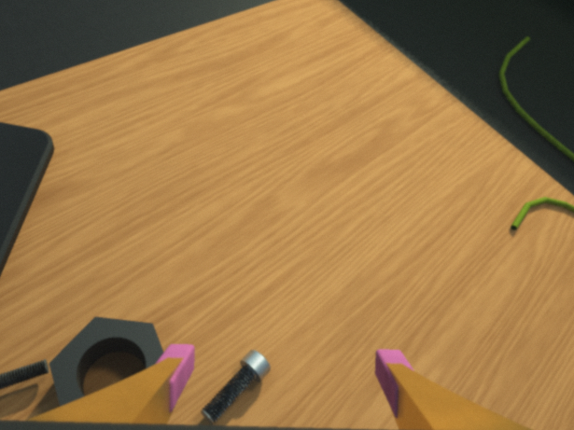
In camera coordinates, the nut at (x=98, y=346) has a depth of 7 in.
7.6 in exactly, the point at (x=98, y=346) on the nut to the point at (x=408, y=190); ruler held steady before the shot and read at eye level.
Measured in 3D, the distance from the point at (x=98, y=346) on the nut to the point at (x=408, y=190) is 7.6 in.
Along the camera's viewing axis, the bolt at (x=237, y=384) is 7.4 in out.
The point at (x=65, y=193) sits 8.9 in from the camera.
